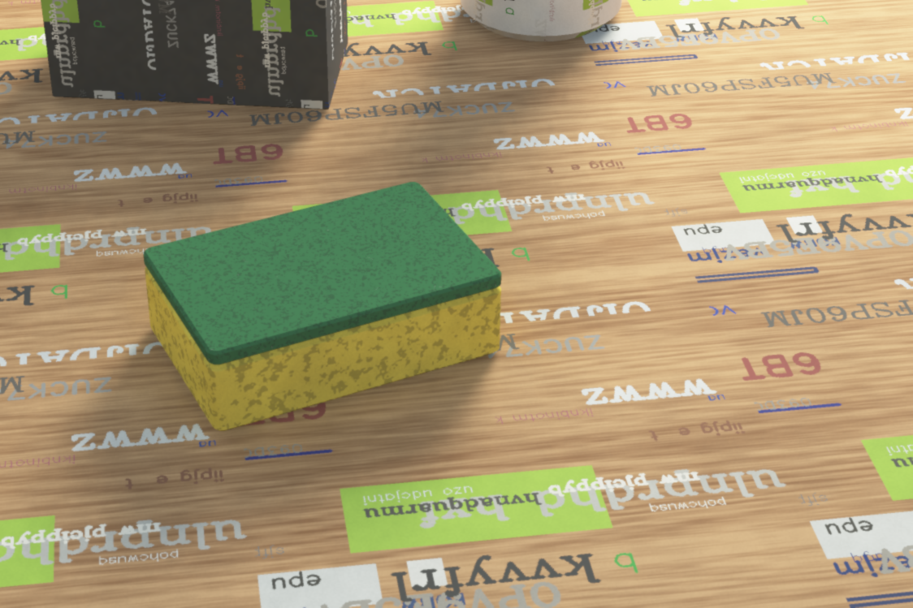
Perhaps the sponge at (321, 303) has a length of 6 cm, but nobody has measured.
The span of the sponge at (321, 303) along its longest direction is 12 cm.
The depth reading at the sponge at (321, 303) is 68 cm.
